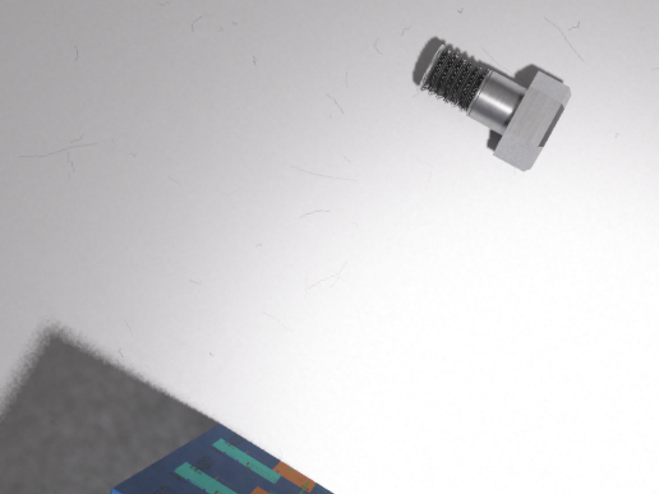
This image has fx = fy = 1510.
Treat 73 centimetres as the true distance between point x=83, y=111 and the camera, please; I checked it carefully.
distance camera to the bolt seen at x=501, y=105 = 69 centimetres.
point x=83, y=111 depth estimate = 73 centimetres.
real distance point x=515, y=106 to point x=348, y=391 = 16 centimetres.
